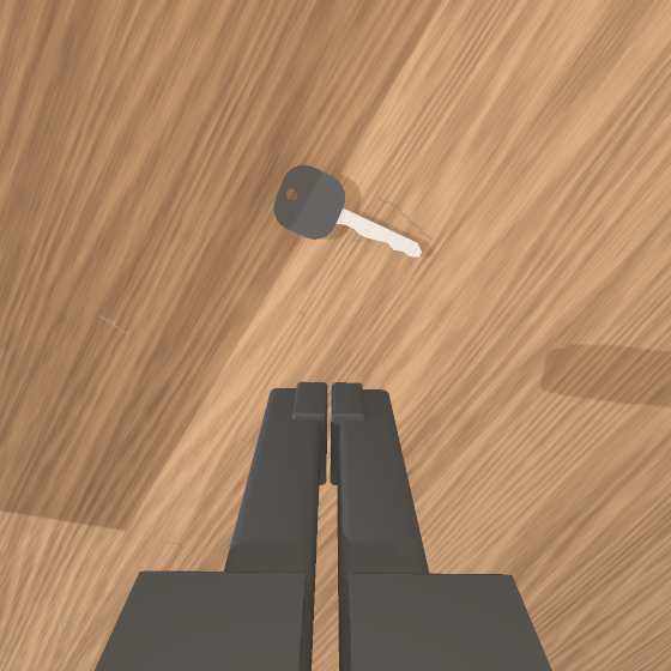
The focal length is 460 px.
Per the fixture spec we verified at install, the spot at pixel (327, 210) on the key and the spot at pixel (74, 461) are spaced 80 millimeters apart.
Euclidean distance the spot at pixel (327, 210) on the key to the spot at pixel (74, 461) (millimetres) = 80
